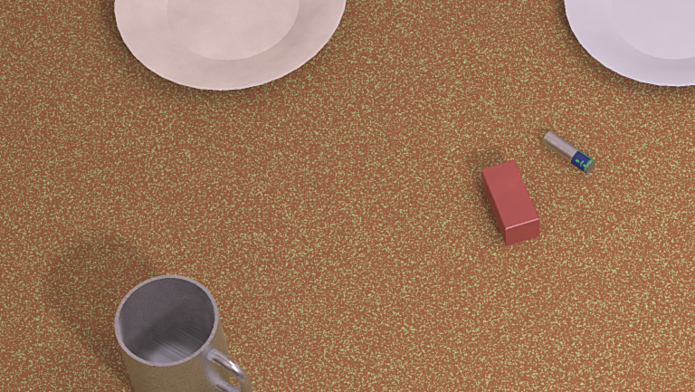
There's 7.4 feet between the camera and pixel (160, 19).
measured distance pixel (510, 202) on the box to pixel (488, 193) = 0.1 feet
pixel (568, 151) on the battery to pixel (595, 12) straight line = 0.5 feet
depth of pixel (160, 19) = 7.4 feet
